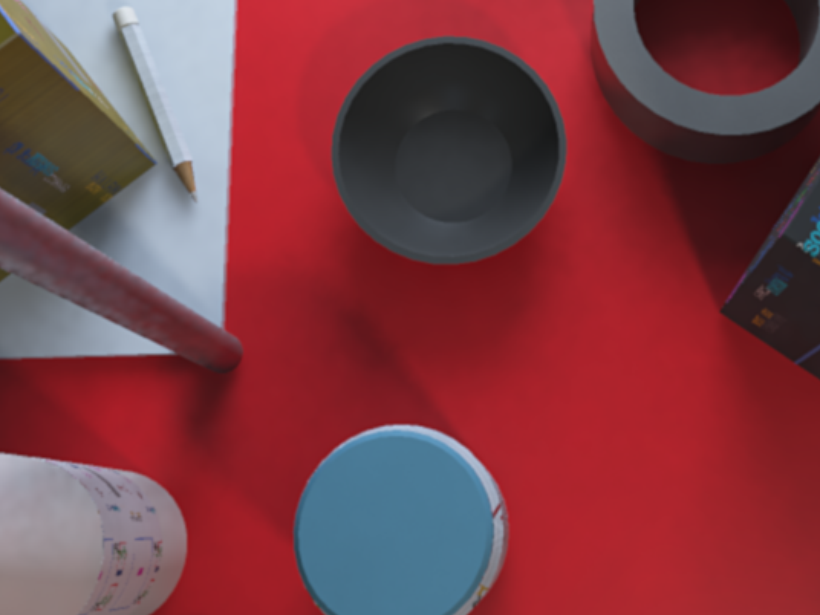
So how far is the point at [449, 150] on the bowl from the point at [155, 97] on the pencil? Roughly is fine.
13 centimetres
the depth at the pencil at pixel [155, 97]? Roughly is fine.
62 centimetres
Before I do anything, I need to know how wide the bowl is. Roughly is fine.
9 centimetres
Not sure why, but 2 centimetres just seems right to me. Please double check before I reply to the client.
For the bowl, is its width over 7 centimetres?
yes
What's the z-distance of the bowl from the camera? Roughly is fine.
63 centimetres
